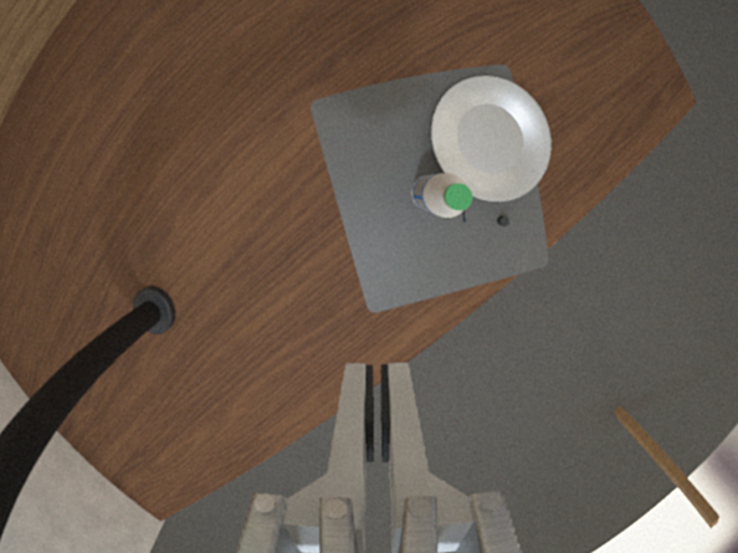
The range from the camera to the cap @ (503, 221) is 512mm.
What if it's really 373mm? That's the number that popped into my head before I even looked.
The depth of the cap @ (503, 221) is 512mm.
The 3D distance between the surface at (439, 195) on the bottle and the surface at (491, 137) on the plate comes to 205mm.
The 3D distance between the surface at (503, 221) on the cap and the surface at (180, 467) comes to 894mm.
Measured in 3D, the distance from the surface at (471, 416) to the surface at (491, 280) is 1457mm.
